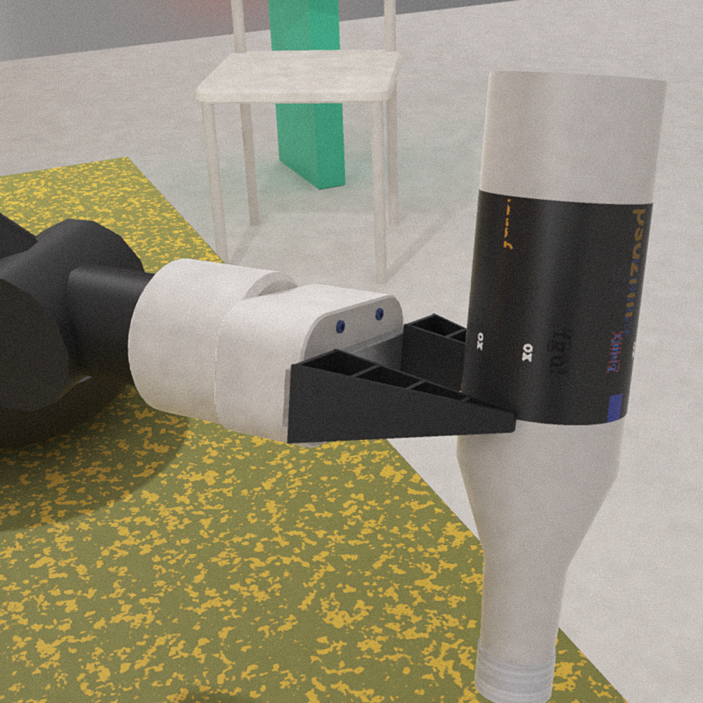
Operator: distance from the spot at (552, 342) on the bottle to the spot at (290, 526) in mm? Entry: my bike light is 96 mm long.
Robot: Going straight from the spot at (552, 342) on the bottle to the spot at (290, 526) covers 297 mm.
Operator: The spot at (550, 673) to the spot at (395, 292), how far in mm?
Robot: A straight line from the spot at (550, 673) to the spot at (395, 292) would be 2074 mm long.
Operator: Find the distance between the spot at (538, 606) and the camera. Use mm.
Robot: The spot at (538, 606) is at a depth of 390 mm.
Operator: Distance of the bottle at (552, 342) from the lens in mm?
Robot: In camera coordinates, the bottle at (552, 342) has a depth of 353 mm.
